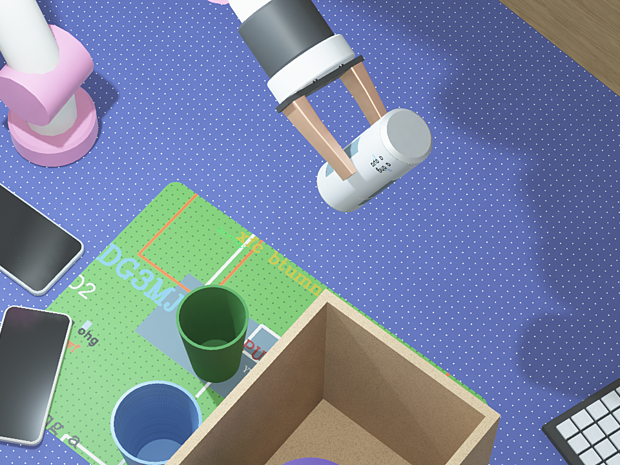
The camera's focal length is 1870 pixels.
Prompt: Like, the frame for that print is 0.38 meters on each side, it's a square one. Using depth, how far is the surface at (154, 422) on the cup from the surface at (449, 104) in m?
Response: They're about 0.51 meters apart.

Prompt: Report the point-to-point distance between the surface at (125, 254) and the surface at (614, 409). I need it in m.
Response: About 0.54 meters apart.

